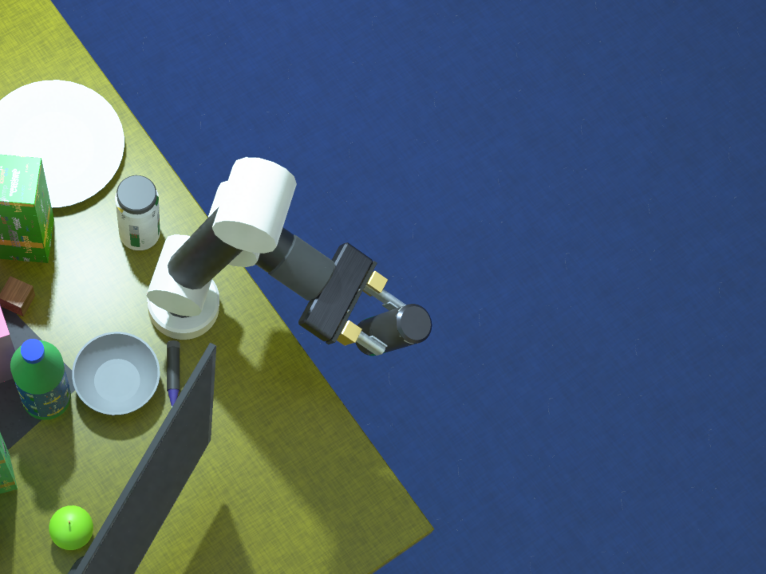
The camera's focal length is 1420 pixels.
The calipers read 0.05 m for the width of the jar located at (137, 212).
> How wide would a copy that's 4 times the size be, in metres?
0.2 m.
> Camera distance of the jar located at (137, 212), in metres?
About 1.67 m.
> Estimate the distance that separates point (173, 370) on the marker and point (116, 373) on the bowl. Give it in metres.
About 0.07 m.
